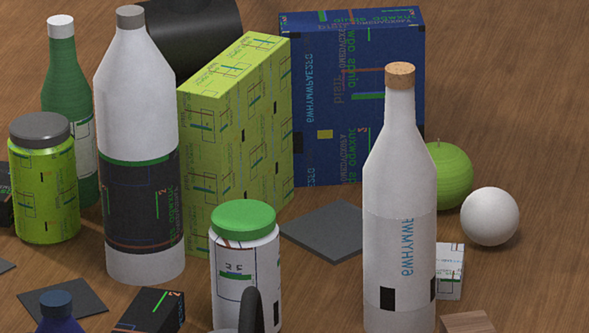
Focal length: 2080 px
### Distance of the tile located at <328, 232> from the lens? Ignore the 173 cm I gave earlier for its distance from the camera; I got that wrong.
238 cm

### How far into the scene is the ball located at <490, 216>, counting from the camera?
231 cm

